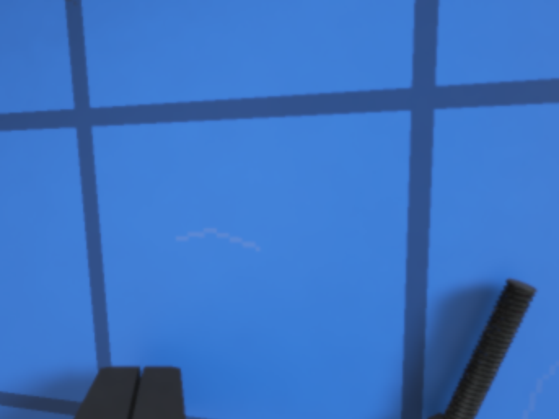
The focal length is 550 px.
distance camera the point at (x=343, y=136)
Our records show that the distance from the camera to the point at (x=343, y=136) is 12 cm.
12 cm
